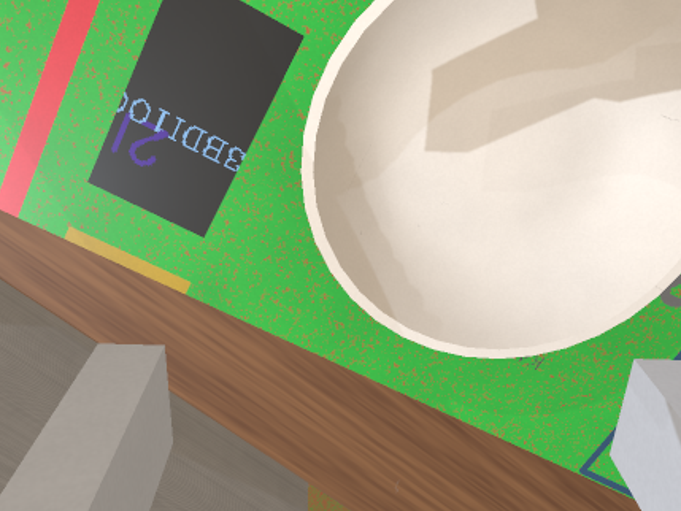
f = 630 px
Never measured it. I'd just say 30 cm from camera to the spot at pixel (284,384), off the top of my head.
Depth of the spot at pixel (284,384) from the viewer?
20.9 cm
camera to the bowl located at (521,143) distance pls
17.4 cm
